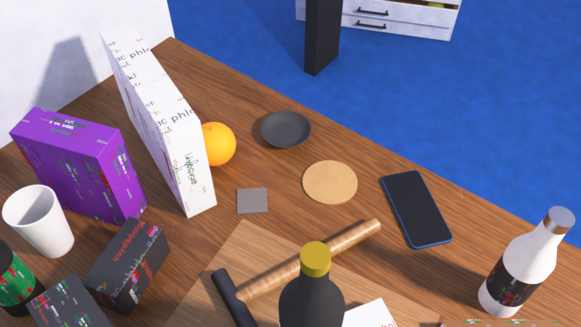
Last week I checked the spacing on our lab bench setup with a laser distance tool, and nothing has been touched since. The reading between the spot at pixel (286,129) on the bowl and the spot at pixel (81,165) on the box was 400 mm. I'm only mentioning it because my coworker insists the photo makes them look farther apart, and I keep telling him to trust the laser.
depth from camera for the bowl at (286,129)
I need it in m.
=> 0.972m
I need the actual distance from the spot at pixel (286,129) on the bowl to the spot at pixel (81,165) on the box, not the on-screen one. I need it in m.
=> 0.4m
